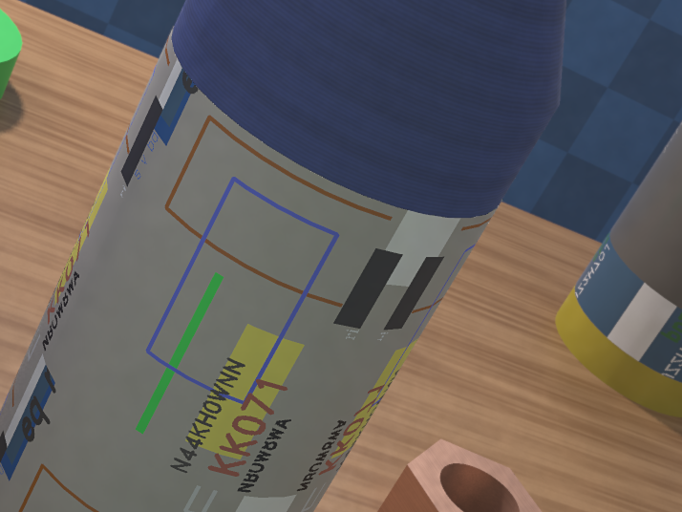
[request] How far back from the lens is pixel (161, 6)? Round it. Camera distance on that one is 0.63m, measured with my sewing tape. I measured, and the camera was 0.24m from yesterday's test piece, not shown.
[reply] 0.63m
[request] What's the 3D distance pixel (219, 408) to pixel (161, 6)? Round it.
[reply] 0.47m
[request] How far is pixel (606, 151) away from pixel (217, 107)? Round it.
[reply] 0.51m
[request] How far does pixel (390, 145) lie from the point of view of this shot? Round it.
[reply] 0.17m
